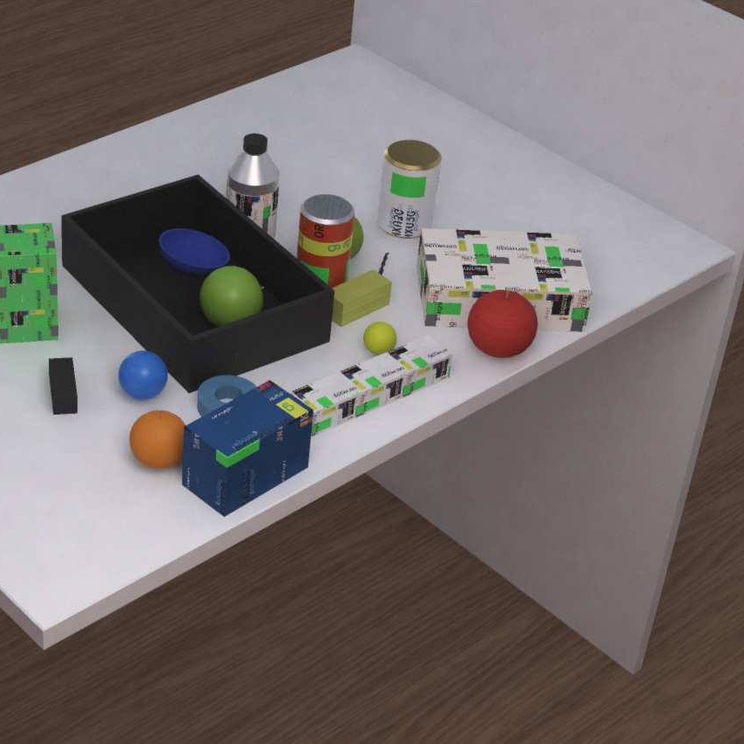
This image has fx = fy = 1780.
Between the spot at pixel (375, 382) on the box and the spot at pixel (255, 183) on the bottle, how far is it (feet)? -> 1.1 ft
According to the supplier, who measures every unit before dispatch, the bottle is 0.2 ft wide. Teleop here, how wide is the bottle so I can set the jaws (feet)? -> 0.2 ft
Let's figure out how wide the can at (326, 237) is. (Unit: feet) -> 0.2 ft
